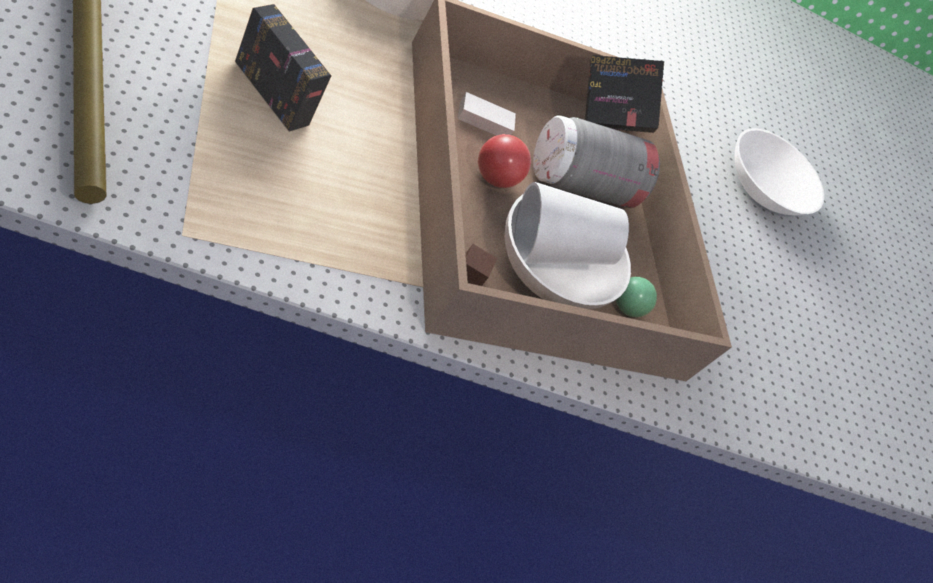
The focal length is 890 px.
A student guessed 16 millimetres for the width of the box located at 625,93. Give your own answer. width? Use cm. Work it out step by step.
Distance ≈ 99.8 cm
Edge pixels: (587, 90), (660, 97)
Size in pixels = √((660 - 587)² + (97 - 90)²) = 73 px
Real size = distance × size in pixels / focal length = 99.8 × 73 / 890 = 8.2 cm
